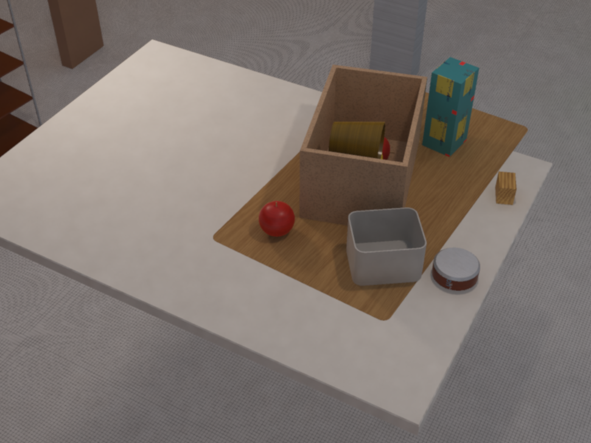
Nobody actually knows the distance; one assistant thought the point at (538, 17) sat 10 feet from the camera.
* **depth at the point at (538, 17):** 12.4 feet
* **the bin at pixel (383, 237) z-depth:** 5.2 feet
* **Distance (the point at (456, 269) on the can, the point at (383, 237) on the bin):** 0.5 feet
